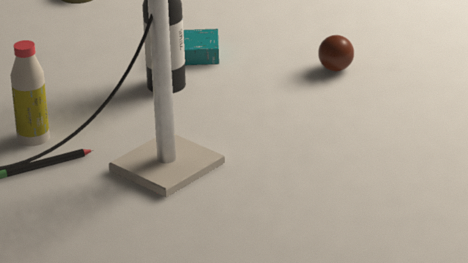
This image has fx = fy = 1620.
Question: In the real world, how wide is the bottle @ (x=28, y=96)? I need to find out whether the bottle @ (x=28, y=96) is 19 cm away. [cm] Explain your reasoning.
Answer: Distance: about 232.8 cm
Edge pixels: (13, 94), (45, 91)
Size in the image = sqrt((45 - 13)^2 + (94 - 91)^2) = 32 px
Real size = distance * size in the image / focal length = 232.8 * 32 / 1620 = 4.6 cm
